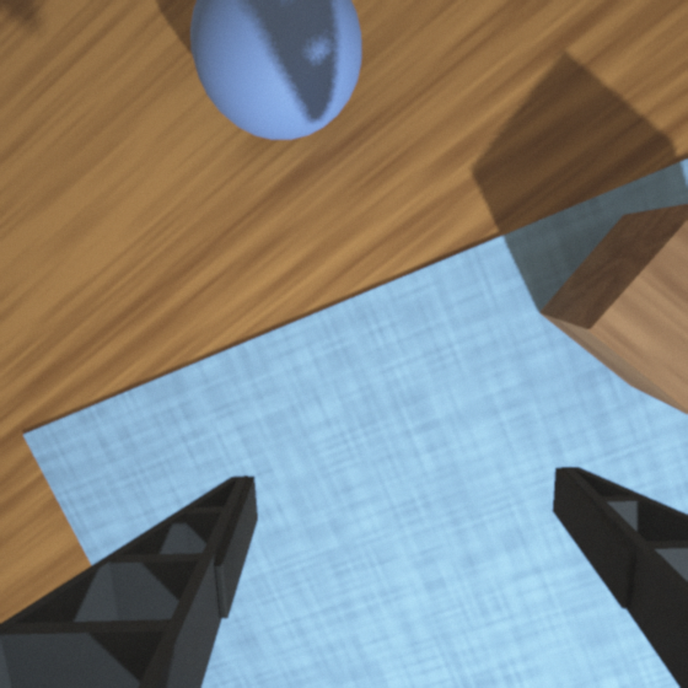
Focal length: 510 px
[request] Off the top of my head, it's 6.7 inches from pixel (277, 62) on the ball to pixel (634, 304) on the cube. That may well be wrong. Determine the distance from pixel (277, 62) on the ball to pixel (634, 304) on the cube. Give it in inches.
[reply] 5.1
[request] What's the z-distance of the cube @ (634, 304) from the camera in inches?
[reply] 6.2
